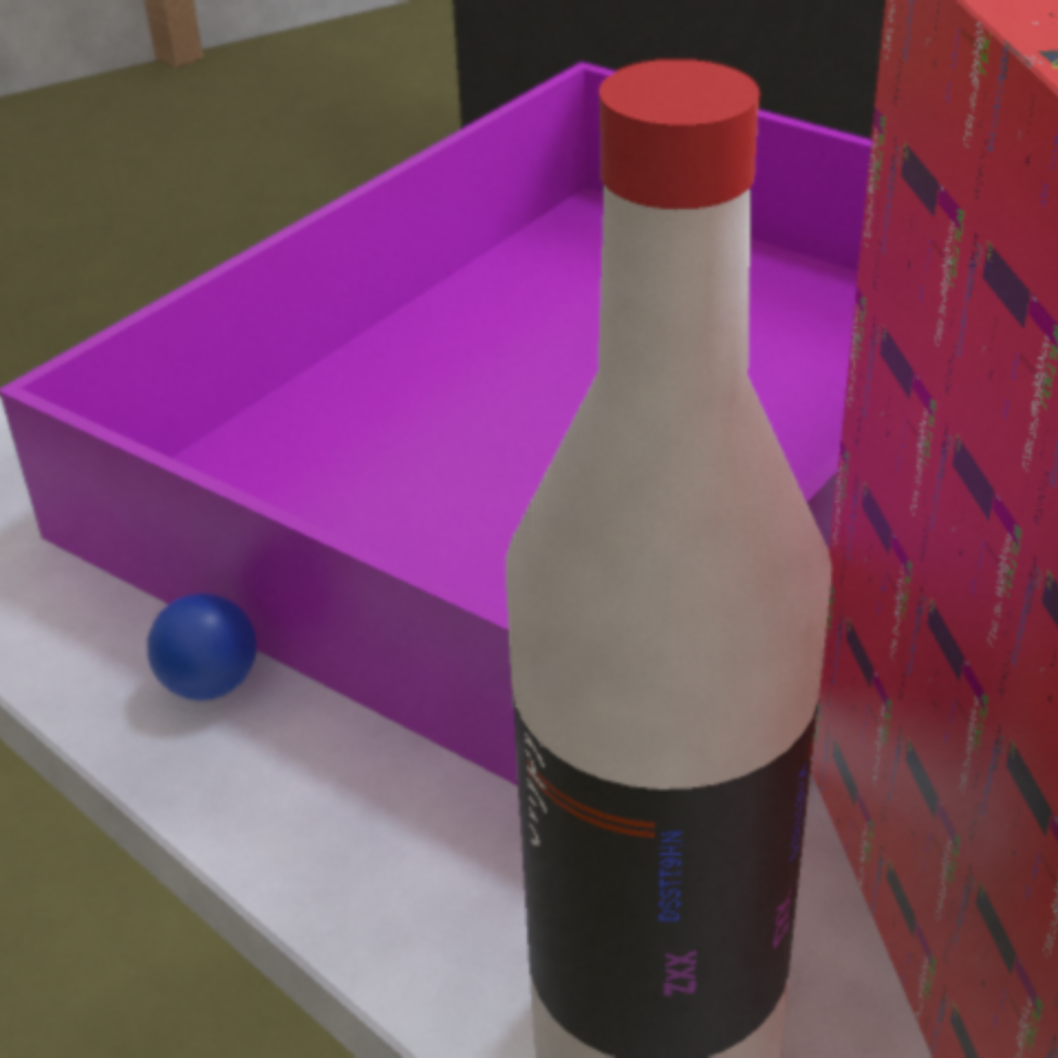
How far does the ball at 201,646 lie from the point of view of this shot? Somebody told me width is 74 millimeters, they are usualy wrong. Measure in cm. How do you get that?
Real size ~ 3.8 cm
Endpoints: (163, 685), (239, 609)
Size in pixels = sqrt((239 - 163)**2 + (685 - 609)**2) = 107 px
Focal length ~ 1580 px
Distance from the camera = focal length * real size / size in pixels = 1580 * 3.8 / 107 = 56.1 cm
